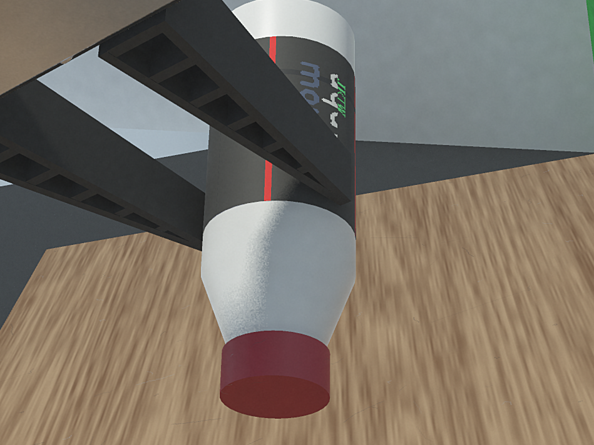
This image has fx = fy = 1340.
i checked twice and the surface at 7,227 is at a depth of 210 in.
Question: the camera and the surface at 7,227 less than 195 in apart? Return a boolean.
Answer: false

